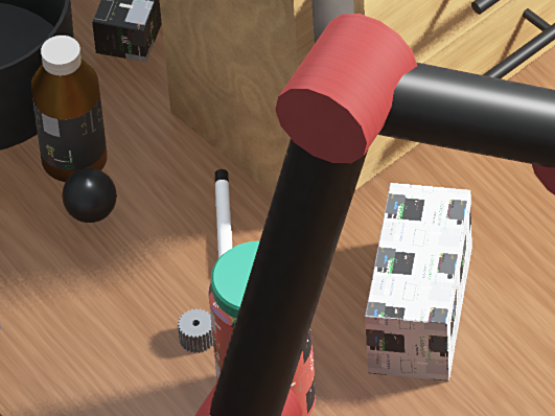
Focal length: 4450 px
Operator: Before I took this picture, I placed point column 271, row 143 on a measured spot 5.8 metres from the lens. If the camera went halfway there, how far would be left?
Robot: Going by the figure you gave, it's 2.9 metres.
